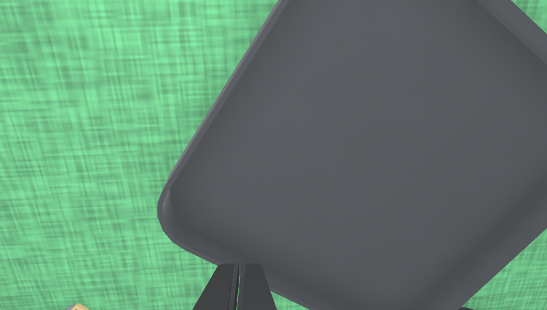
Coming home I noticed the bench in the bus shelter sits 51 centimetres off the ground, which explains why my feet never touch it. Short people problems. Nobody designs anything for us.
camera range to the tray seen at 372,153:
30.5 centimetres
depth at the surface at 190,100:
28 centimetres
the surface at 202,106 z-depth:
28.3 centimetres
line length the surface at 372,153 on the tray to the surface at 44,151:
26.9 centimetres
